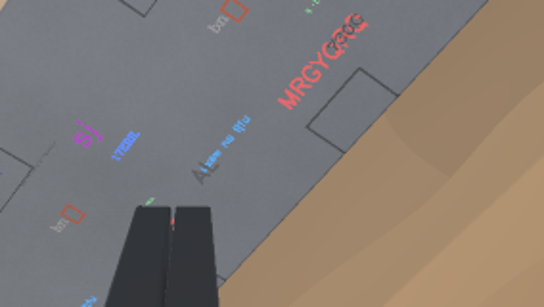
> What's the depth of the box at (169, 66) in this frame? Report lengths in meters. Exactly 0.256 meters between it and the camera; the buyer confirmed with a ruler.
0.256
